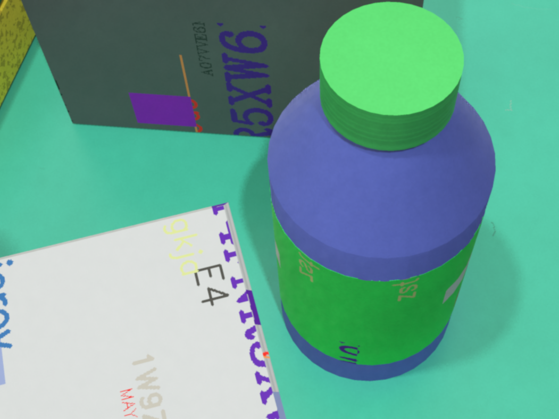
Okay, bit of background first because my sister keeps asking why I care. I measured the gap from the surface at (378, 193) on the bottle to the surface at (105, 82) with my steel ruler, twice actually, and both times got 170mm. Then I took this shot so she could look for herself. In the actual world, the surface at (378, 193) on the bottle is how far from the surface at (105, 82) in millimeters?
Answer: 170 millimetres.
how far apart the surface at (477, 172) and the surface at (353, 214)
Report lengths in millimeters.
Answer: 37 millimetres.
